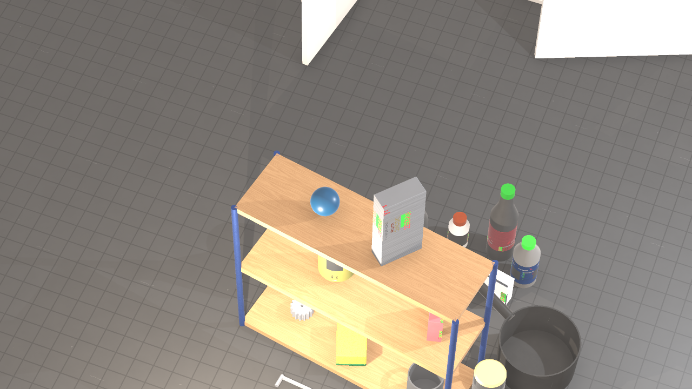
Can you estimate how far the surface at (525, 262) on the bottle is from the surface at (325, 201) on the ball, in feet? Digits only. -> 1.9
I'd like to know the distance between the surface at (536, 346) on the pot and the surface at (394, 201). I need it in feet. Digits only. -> 2.3
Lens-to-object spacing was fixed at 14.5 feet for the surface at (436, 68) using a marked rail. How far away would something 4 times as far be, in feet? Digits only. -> 58
